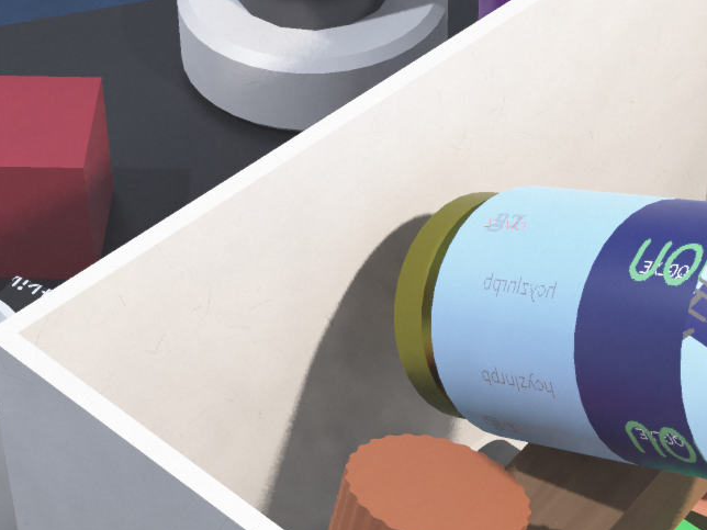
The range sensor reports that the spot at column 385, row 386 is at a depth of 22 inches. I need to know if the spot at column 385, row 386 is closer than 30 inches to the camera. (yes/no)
yes
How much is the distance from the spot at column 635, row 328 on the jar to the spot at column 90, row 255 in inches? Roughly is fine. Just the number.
10
